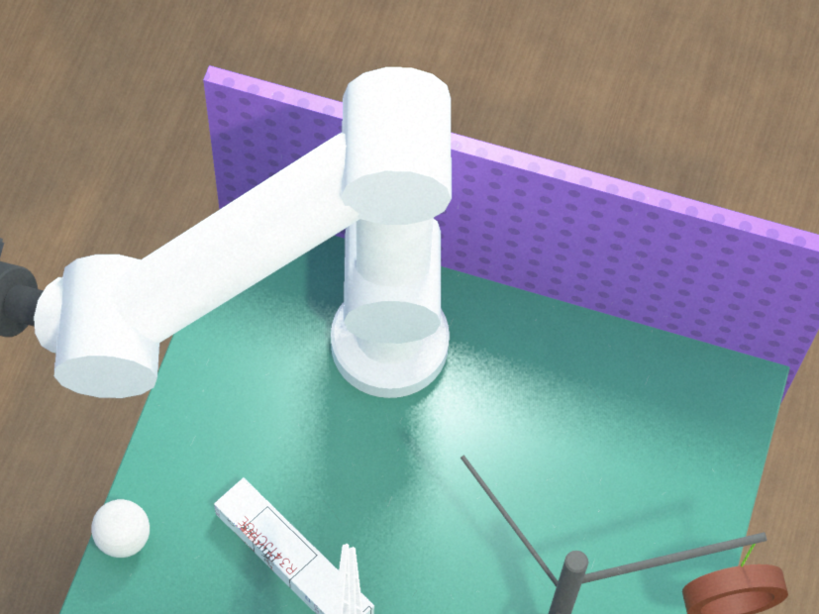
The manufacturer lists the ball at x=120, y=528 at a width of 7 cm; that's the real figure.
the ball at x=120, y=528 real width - 7 cm
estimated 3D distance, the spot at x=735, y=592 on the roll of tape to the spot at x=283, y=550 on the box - 57 cm
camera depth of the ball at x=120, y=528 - 234 cm
